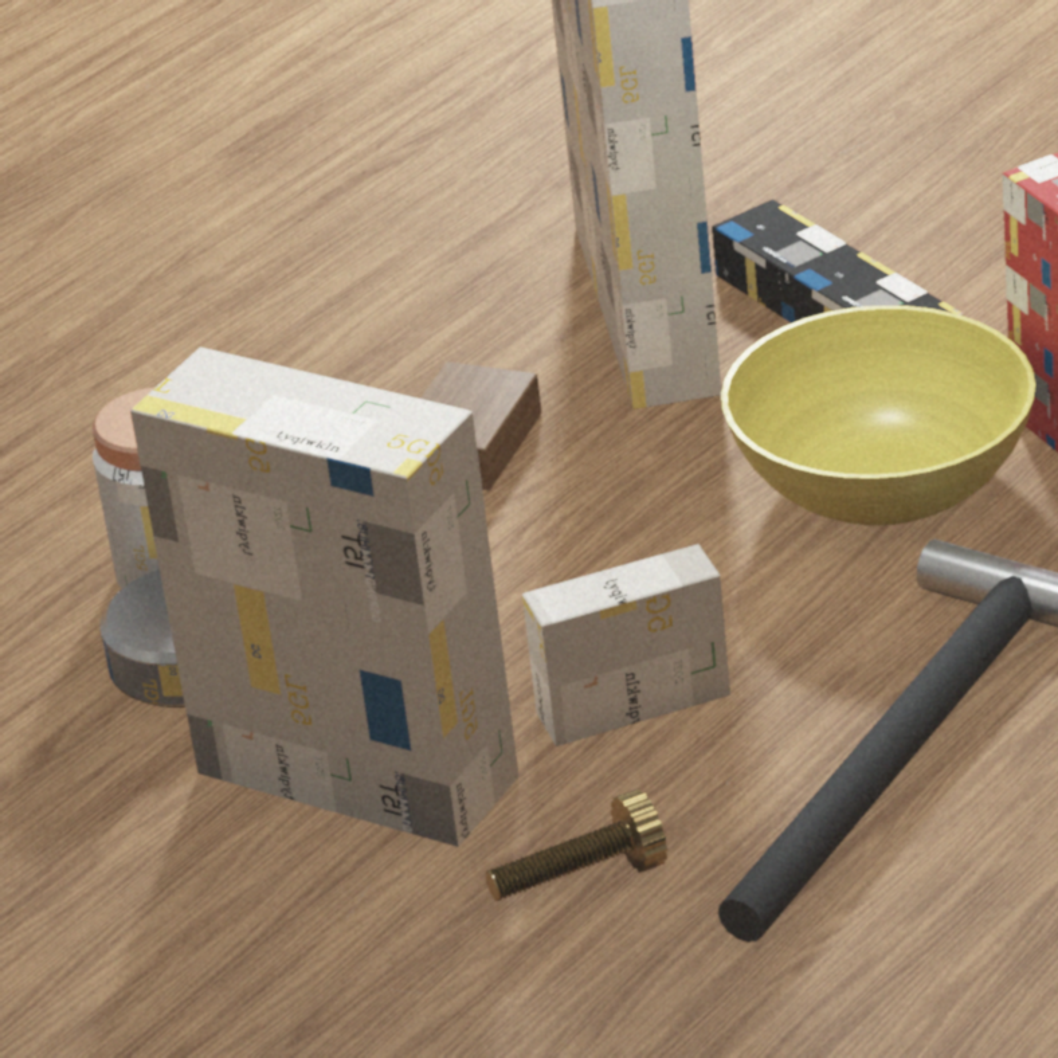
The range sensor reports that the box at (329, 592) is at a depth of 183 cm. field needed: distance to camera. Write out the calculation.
Depth = 183.0 cm (from the question)
So the depth is 183.0 cm.
